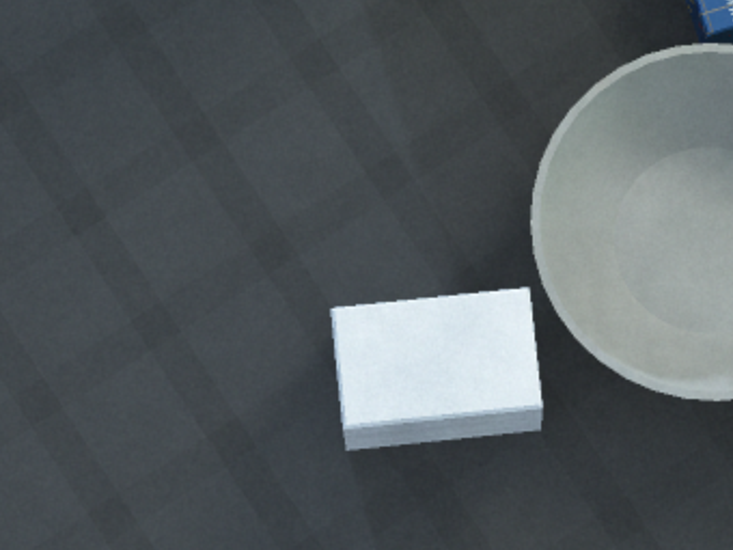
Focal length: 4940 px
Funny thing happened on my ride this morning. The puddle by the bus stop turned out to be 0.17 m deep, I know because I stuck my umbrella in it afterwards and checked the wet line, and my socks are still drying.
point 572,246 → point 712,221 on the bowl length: 0.05 m
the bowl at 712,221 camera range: 1.7 m
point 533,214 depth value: 1.67 m
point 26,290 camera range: 1.7 m
